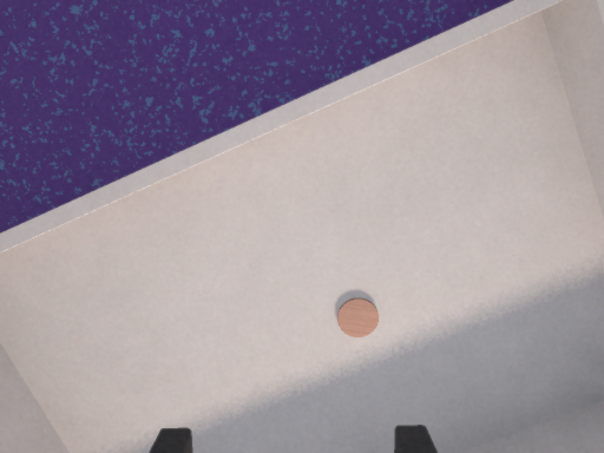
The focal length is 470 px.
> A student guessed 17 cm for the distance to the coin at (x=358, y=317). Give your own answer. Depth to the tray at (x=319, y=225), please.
Roughly 20.2 cm
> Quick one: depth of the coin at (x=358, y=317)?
Roughly 20.9 cm
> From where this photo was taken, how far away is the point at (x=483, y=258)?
Roughly 20.5 cm
